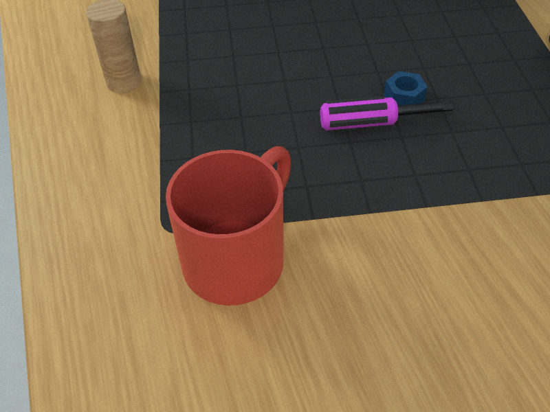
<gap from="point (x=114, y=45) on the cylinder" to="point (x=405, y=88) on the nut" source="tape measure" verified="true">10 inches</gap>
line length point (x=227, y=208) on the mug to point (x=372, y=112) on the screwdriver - 5.9 inches
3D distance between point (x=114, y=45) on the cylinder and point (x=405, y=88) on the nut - 10 inches
